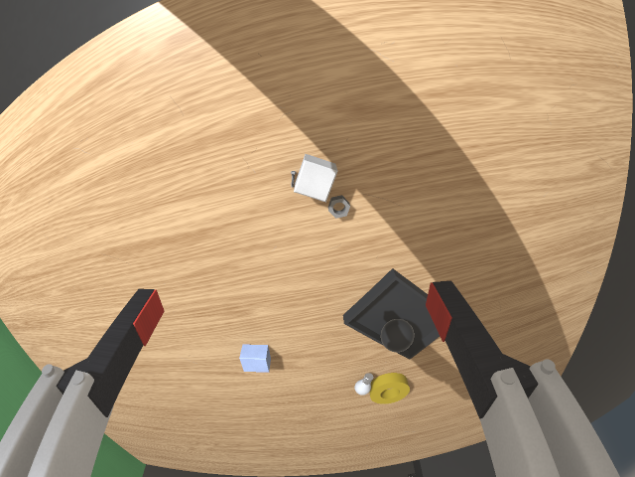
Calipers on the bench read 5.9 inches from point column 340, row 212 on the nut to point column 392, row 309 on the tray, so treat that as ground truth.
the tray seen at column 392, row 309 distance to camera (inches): 14.4
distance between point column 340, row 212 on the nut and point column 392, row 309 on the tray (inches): 5.9
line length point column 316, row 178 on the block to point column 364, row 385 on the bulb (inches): 12.7
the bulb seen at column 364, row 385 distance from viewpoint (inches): 16.4
